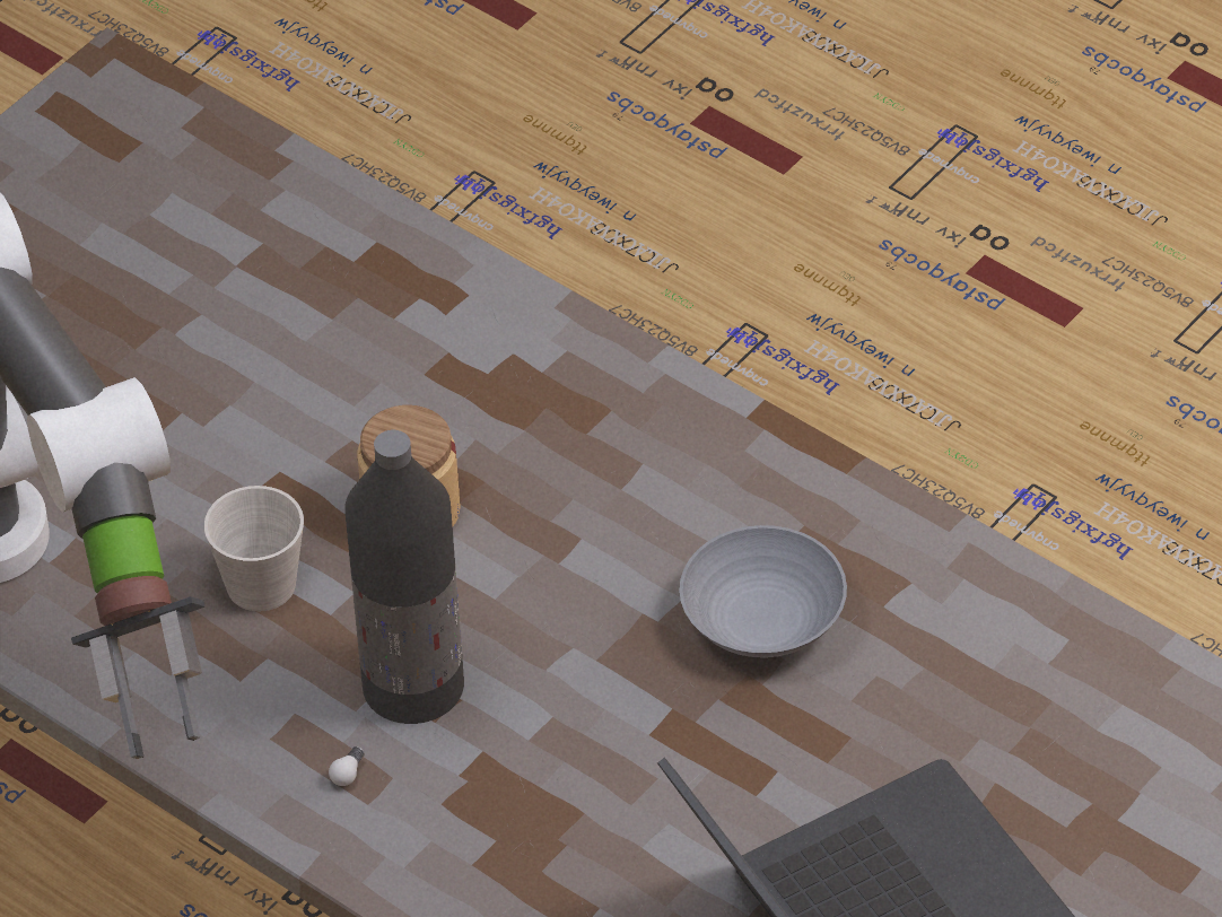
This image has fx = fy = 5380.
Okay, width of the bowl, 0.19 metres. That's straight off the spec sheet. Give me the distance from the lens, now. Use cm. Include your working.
Physical size = 19.0 cm (from the question)
Endpoints: (680, 591), (846, 591)
Size in the image = 846 - 680 = 166 px
Distance from the camera = focal length × physical size / size in the image = 5380 × 19.0 / 166 = 615.8 cm
